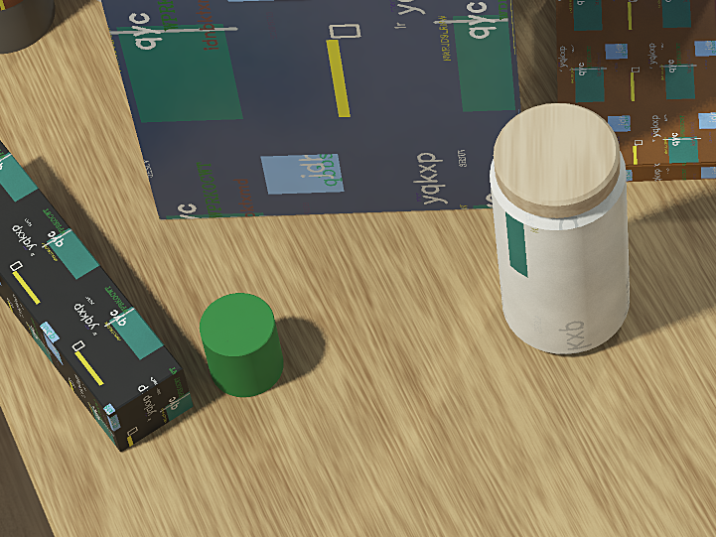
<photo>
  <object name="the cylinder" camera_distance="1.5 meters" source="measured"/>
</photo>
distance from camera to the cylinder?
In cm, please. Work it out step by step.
Distance from the camera: about 150.0 cm, as given
There's nothing to calculate: the depth is 150.0 cm.
